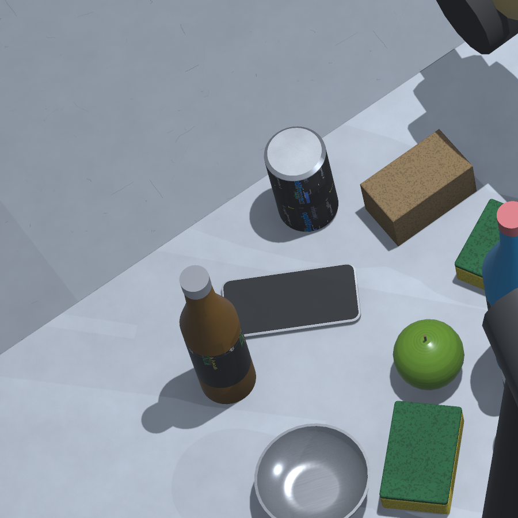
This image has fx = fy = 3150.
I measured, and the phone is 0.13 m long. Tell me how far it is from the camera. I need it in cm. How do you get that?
True size = 13.0 cm, as given
Edges: (235, 309), (358, 292)
Size in the image = sqrt((358 - 235)^2 + (309 - 292)^2) = 124 px
Distance from the camera = focal length * true size / size in the image = 3150 * 13.0 / 124 = 330.2 cm
